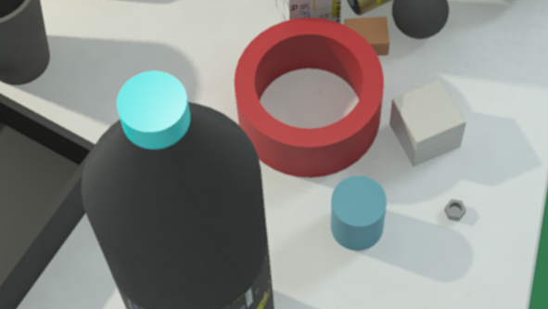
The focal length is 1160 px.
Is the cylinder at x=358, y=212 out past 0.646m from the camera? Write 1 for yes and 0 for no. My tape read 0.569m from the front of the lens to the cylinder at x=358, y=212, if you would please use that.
0.
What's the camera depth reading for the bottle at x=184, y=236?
0.402m.
